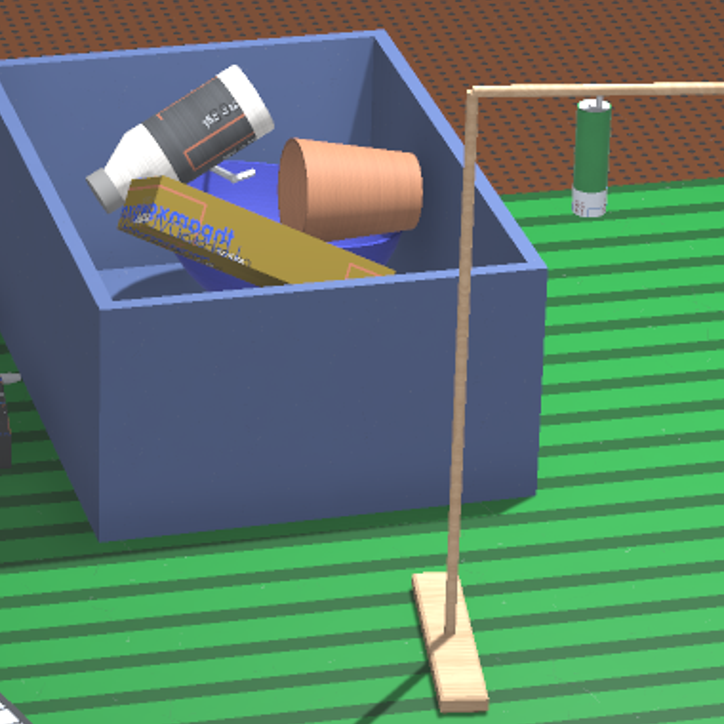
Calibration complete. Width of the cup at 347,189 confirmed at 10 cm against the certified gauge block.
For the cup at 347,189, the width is 10 cm.
